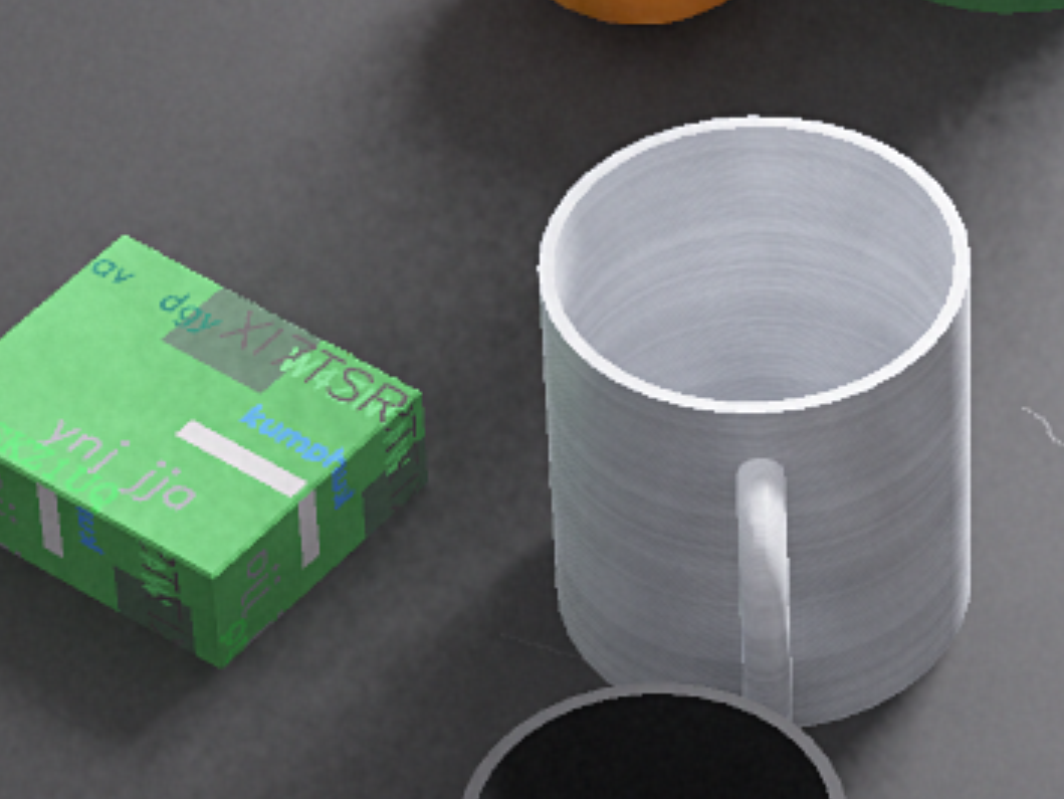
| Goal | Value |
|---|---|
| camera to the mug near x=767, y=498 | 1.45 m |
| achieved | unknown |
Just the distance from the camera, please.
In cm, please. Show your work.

Actual size ≈ 8.9 cm
Edges: (547, 422), (969, 422)
Apparent size = 969 − 547 = 422 px
Focal length ≈ 7800 px
Distance from the camera = focal length × actual size / apparent size = 7800 × 8.9 / 422 = 164.5 cm
